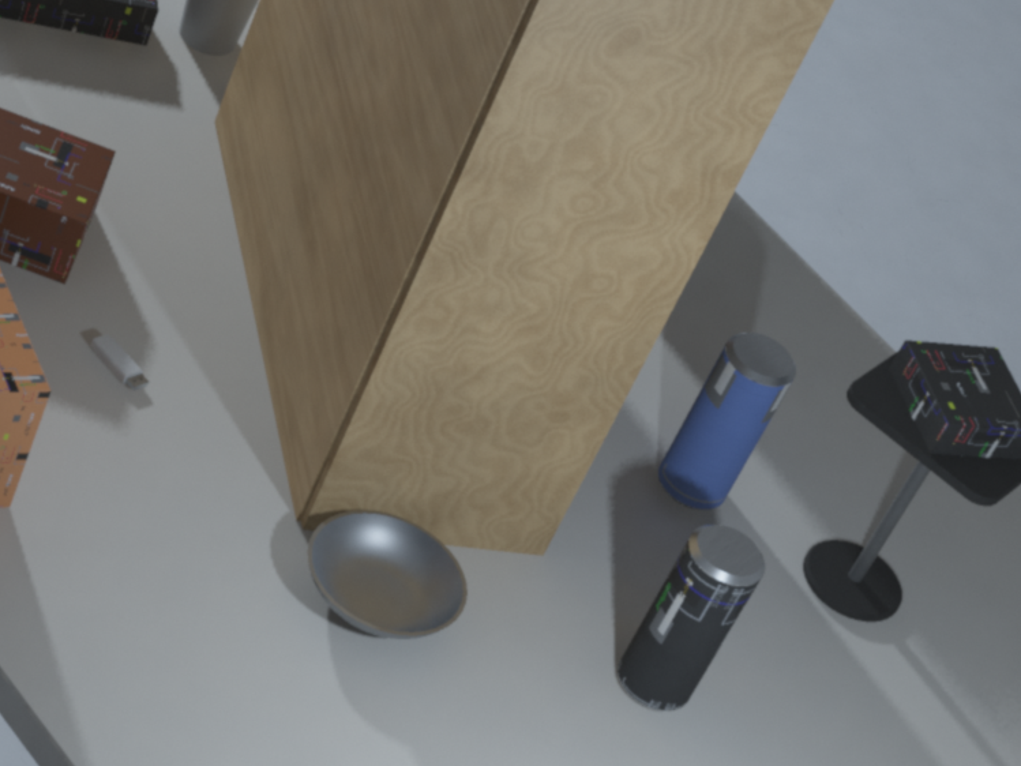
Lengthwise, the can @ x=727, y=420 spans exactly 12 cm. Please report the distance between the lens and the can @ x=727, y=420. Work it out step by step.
Physical size ≈ 12.0 cm (given)
Endpoints: (680, 504), (772, 338)
Size in the image = √((772 − 680)² + (504 − 338)²) = 190 px
Focal length ≈ 3130 px
Distance = focal length × physical size / size in the image = 3130 × 12.0 / 190 = 197.7 cm
